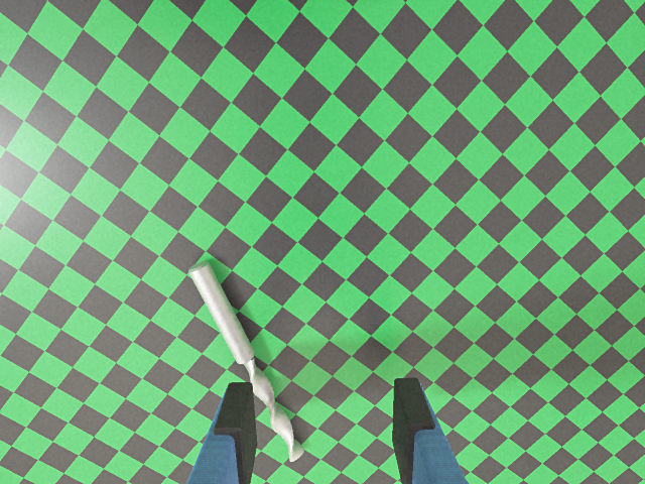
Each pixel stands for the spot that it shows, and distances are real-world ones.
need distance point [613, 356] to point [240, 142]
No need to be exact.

13 centimetres.

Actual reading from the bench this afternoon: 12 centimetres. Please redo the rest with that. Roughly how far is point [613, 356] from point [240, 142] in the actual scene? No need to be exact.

12 centimetres.

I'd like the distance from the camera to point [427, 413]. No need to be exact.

9 centimetres.

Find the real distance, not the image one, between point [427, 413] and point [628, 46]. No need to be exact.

9 centimetres.

